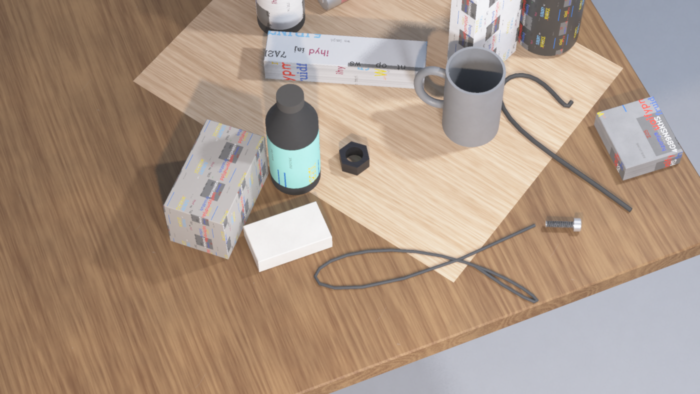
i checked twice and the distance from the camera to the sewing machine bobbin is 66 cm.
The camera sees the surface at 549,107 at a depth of 185 cm.
